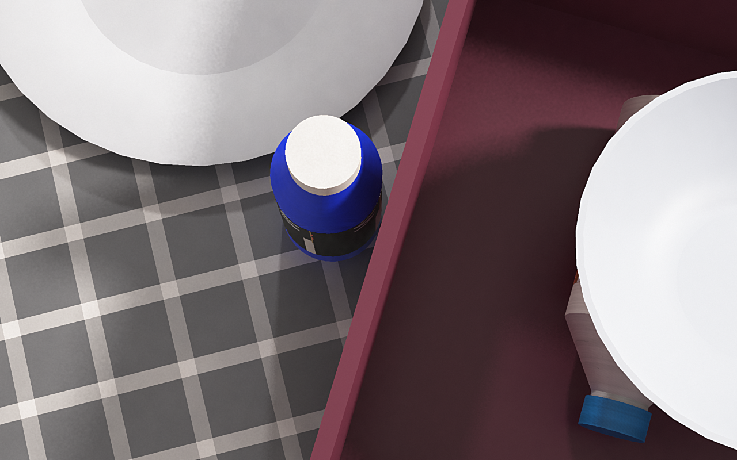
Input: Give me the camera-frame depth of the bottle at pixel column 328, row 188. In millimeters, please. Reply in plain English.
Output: The distance from the camera to the bottle at pixel column 328, row 188 is 536 mm.
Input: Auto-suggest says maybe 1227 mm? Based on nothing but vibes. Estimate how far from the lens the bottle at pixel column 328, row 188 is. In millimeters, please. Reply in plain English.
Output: The z-distance from the camera to the bottle at pixel column 328, row 188 is 536 mm.
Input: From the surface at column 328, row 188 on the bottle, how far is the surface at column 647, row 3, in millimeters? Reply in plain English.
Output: In the real scene, the surface at column 328, row 188 on the bottle and the surface at column 647, row 3 are separated by 197 mm, point to point.
